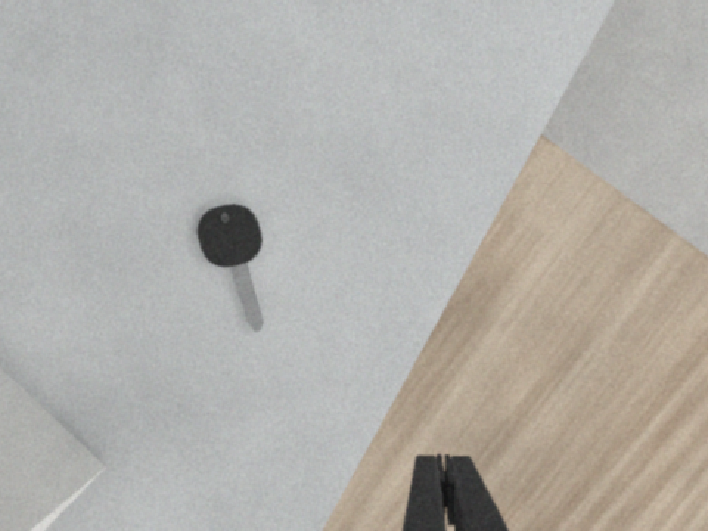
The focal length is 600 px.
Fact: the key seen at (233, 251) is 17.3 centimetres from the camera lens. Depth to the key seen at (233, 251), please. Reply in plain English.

Seen from the camera, the key seen at (233, 251) lies at a depth of 17.3 centimetres.

